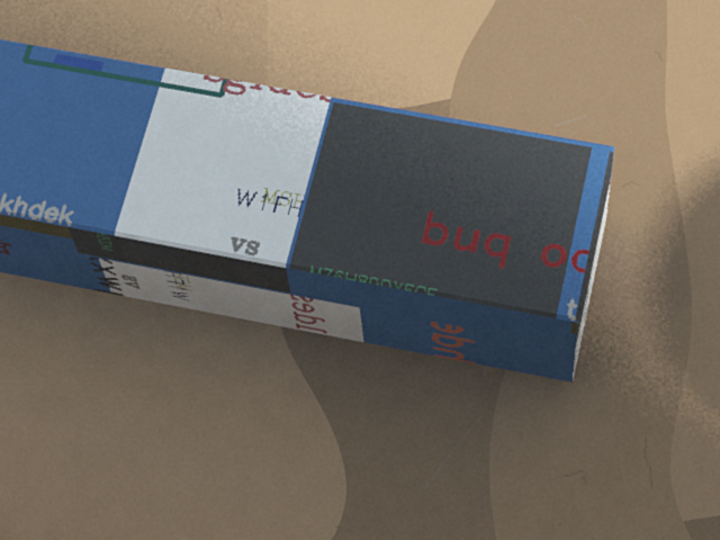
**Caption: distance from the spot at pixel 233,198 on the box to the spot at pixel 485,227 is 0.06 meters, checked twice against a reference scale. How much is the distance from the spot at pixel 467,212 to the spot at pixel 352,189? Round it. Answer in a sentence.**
The vector from the spot at pixel 467,212 to the spot at pixel 352,189 has a length of 0.03 meters.

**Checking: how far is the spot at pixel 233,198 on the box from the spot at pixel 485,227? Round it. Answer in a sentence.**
The straight-line distance between the spot at pixel 233,198 on the box and the spot at pixel 485,227 is 0.06 meters.

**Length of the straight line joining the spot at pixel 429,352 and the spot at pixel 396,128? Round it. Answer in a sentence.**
A straight line from the spot at pixel 429,352 to the spot at pixel 396,128 would be 0.06 meters long.

